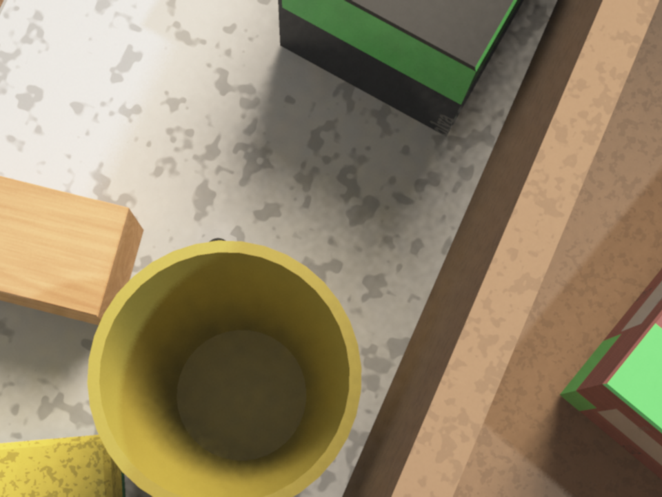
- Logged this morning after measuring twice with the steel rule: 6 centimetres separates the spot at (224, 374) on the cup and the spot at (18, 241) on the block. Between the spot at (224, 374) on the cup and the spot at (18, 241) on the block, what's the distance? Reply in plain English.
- The answer is 6 centimetres.
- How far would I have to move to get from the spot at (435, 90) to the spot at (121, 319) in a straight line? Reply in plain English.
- I get 9.7 centimetres.
